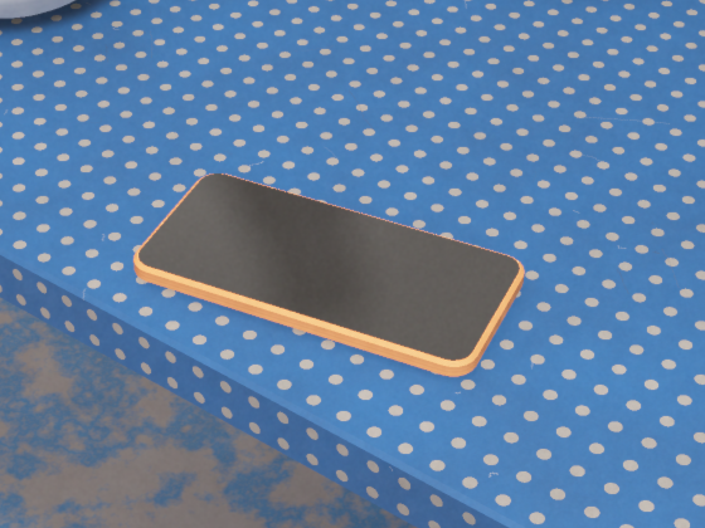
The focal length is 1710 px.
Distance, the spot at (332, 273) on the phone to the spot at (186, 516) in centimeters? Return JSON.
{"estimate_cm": 94.1}
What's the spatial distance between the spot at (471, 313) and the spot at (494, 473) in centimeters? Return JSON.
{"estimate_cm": 7.9}
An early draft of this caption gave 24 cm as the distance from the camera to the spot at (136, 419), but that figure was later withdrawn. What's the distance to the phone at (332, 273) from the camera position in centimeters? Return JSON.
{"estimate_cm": 69.6}
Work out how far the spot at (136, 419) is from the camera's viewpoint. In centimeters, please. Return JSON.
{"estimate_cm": 169.1}
